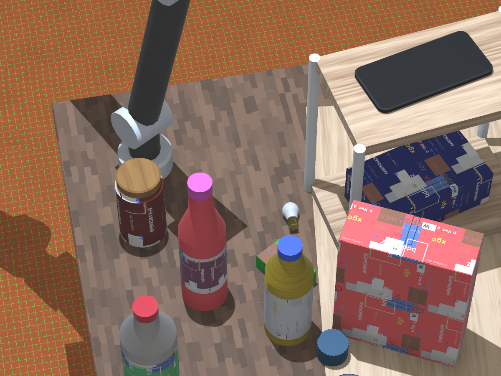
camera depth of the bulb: 2.12 meters
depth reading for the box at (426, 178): 2.08 meters
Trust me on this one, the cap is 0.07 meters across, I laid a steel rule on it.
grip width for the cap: 0.07 meters
